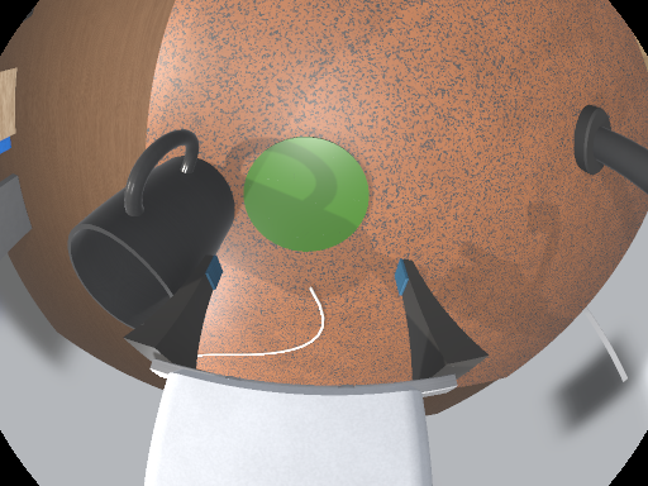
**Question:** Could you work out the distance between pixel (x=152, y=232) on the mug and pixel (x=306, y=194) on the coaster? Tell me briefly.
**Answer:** About 0.119 m apart.

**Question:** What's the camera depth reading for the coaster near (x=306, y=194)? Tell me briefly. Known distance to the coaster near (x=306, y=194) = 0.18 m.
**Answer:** That's 0.18 m.

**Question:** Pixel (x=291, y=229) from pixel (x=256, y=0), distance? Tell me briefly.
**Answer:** Straight line: 0.189 m.

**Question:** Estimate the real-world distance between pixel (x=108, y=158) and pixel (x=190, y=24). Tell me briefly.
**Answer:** Straight line: 1.217 m.

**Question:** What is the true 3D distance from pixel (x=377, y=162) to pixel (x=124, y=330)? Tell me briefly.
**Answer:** It comes to 2.788 m.

